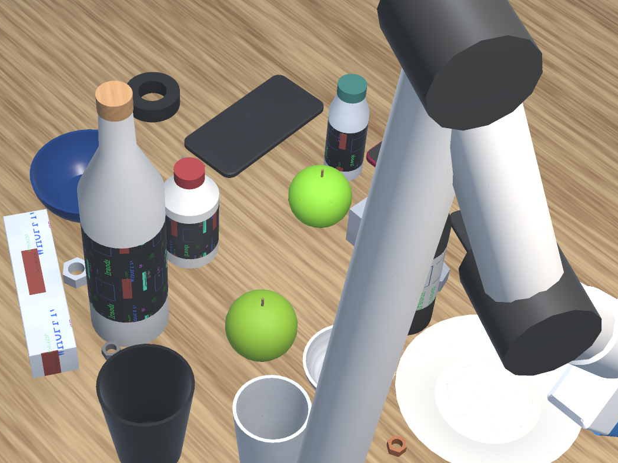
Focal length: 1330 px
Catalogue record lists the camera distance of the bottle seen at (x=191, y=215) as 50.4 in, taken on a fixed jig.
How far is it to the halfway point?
25.2 in

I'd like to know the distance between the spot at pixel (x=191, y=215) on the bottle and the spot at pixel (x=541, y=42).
21.4 in

